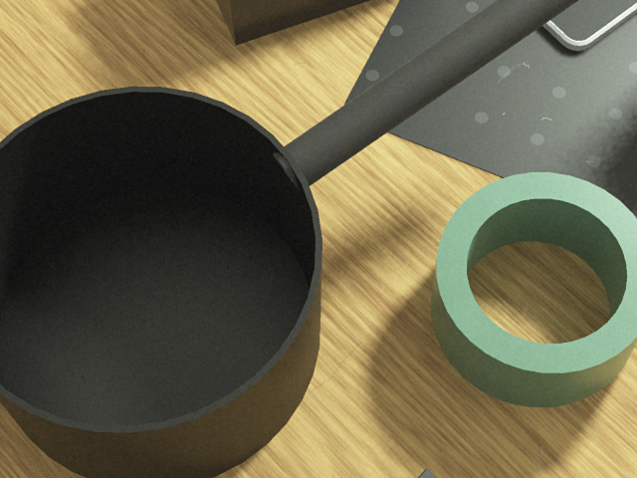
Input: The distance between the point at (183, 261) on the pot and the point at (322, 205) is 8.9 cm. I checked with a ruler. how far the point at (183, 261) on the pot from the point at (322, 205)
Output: 8.9 cm
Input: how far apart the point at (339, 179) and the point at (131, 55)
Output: 15.8 cm
